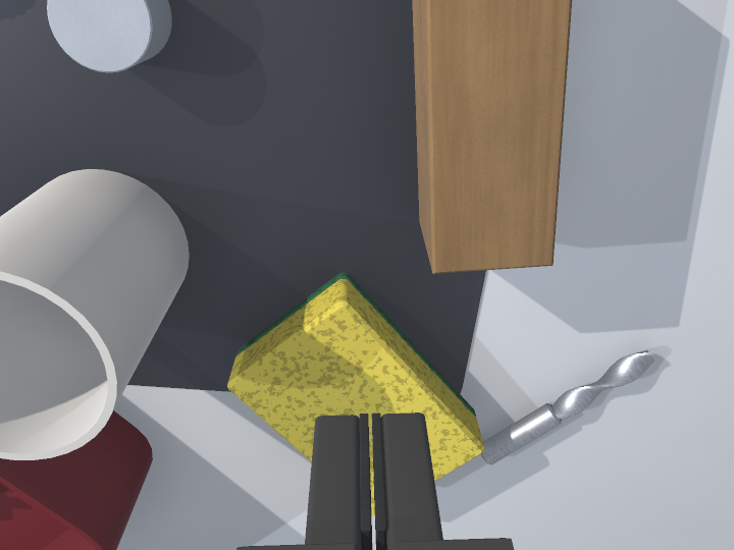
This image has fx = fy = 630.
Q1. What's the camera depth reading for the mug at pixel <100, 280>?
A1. 21.1 cm

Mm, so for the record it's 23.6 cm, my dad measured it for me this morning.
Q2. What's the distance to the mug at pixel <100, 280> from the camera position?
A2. 23.6 cm

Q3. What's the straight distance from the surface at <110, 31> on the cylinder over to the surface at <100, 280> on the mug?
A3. 10.1 cm

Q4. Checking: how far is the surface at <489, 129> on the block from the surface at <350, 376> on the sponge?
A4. 14.7 cm

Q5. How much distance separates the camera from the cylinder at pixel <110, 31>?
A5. 25.1 cm

